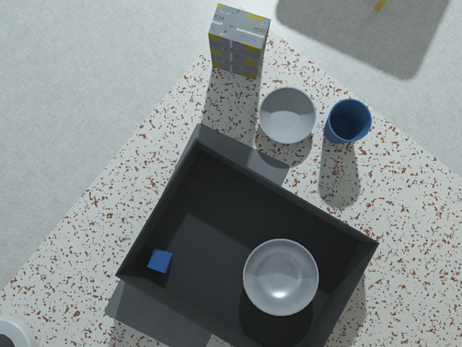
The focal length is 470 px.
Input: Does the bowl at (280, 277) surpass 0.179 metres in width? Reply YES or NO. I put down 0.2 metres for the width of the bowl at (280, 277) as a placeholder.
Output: NO.
